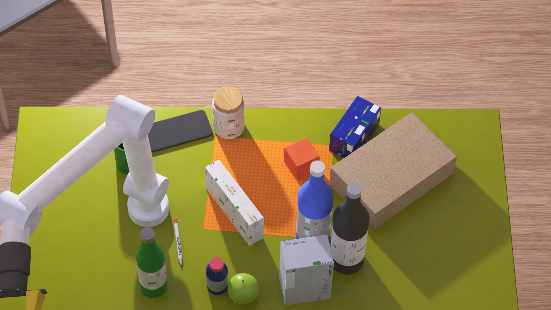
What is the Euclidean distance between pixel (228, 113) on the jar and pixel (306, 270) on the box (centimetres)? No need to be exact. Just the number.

46

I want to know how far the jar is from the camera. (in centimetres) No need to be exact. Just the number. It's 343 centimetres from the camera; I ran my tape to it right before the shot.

343

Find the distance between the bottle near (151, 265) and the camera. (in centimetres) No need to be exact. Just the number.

318

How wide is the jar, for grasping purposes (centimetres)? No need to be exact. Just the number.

7

